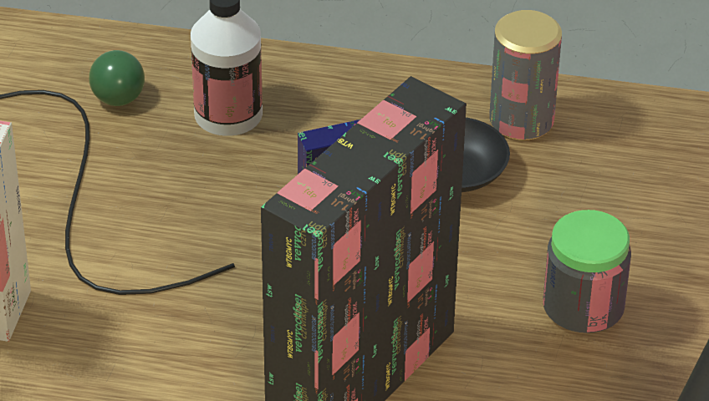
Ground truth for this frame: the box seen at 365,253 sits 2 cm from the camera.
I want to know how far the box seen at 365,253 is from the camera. About 2.04 m, going by the photo. Is 2 cm a typo?
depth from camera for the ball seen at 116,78 I'd say 2.46 m.
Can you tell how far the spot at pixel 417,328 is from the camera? Close to 2.2 m.
